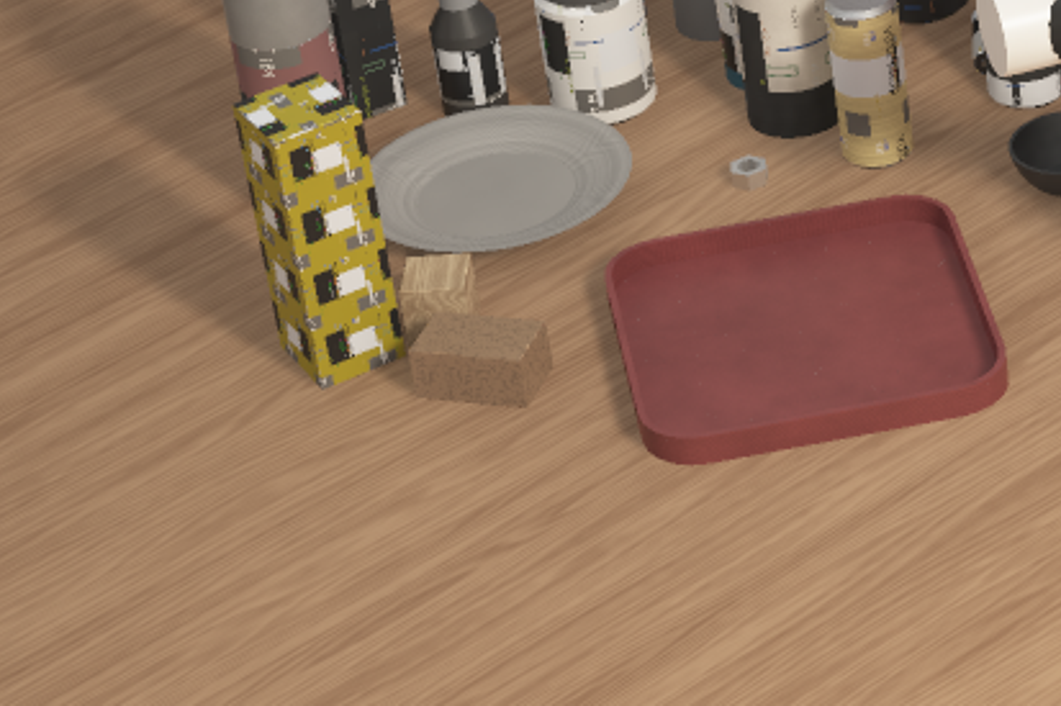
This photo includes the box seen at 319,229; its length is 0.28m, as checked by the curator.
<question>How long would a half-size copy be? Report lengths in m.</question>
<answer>It works out to 0.14m.</answer>
